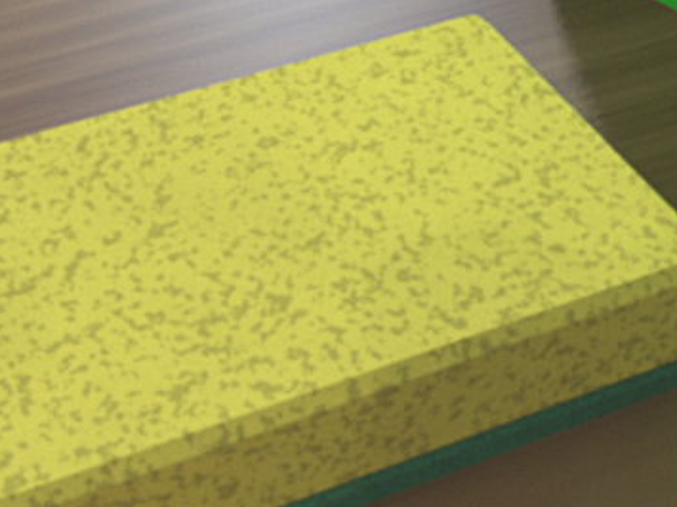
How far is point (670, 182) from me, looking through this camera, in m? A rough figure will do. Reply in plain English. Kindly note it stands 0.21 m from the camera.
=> The camera is 0.21 m from point (670, 182).
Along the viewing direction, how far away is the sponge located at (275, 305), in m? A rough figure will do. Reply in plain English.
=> The camera is 0.16 m from the sponge located at (275, 305).
